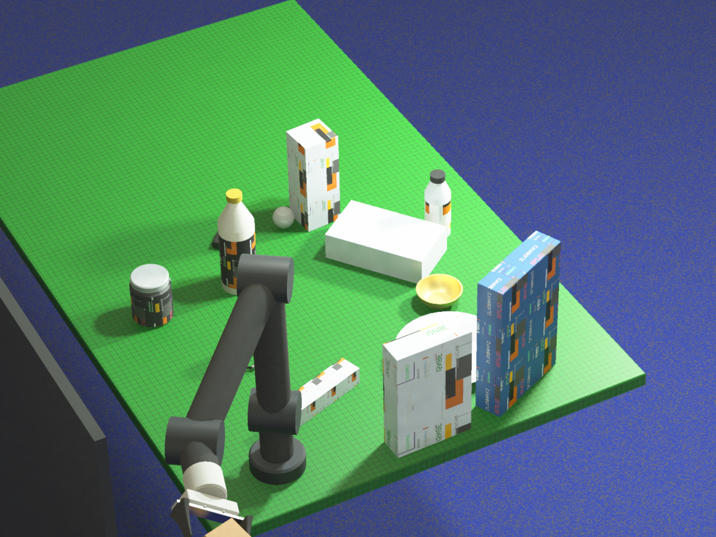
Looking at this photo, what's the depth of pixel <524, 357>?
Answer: around 440 cm
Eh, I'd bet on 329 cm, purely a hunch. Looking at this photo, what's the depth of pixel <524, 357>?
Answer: around 440 cm
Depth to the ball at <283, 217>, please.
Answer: around 481 cm
